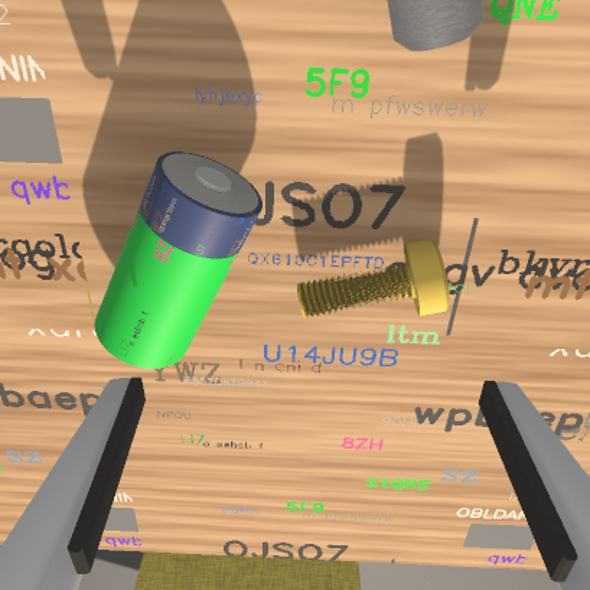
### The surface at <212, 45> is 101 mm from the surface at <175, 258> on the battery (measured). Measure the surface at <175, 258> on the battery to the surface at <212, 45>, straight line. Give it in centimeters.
It comes to 10.1 cm.

